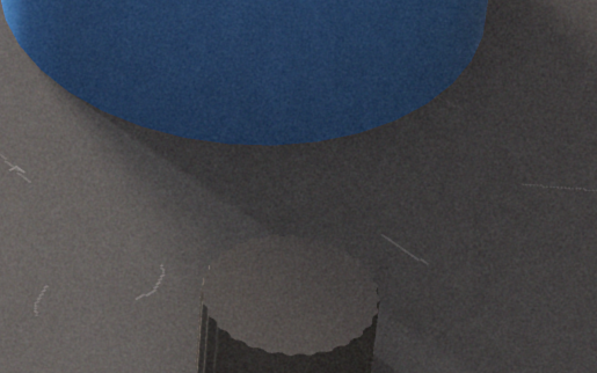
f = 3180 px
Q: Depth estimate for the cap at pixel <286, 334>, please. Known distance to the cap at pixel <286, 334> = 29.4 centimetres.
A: 29.4 centimetres
